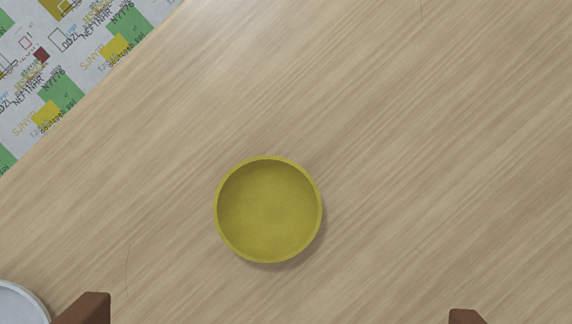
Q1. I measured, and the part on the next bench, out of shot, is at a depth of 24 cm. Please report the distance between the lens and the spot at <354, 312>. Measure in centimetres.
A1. 39.2

